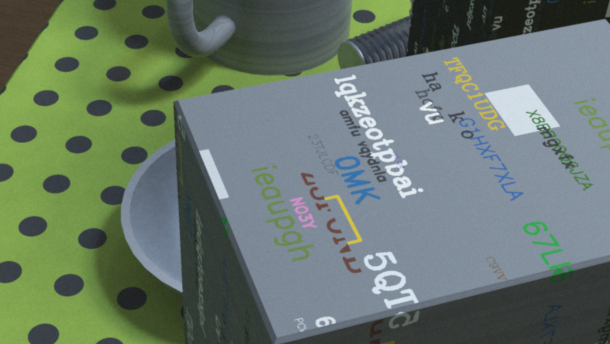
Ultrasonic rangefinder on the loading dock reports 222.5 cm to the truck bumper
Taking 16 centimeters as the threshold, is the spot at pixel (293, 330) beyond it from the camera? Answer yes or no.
yes

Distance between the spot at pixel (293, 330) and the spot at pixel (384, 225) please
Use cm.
2.9 centimeters

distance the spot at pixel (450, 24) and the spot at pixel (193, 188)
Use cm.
15.7 centimeters

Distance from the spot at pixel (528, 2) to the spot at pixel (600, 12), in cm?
2.4 centimeters

